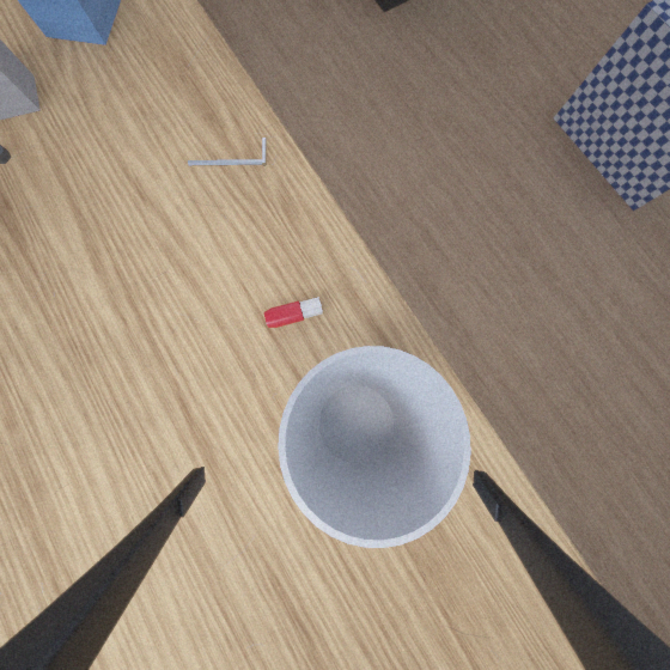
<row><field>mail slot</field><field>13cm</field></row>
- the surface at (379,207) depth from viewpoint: 126.9cm
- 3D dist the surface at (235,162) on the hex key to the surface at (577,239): 147.1cm
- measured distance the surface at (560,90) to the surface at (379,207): 100.7cm
